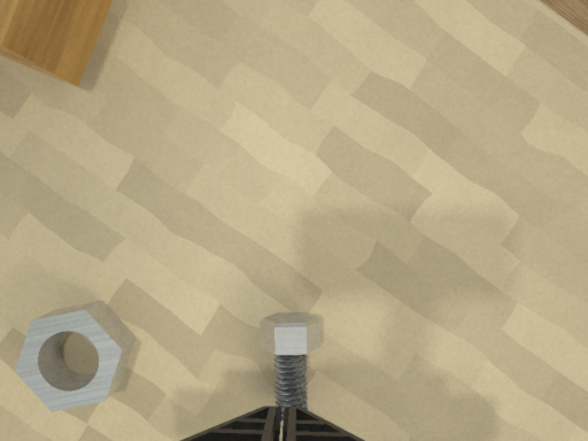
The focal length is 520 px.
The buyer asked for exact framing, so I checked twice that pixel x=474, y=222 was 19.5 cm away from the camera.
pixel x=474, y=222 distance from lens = 19.5 cm.
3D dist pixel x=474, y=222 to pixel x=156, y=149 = 12.1 cm.
